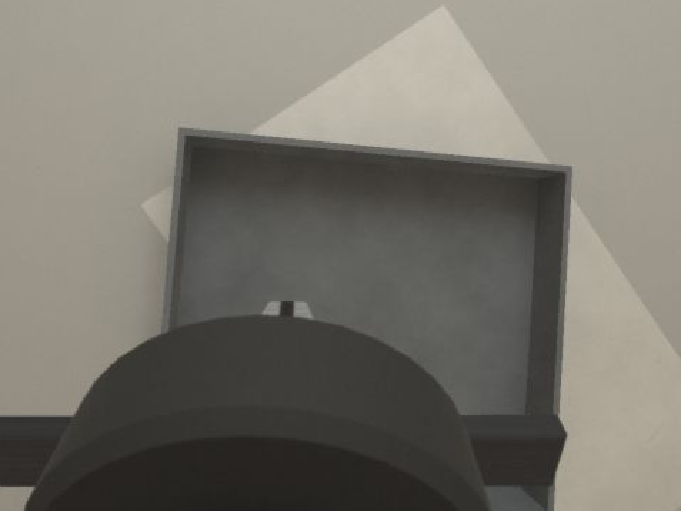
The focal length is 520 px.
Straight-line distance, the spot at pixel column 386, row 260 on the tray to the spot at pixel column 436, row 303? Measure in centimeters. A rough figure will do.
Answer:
5 centimeters.
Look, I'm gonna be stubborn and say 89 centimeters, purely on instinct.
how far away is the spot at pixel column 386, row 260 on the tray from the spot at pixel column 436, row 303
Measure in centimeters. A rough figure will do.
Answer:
5 centimeters.
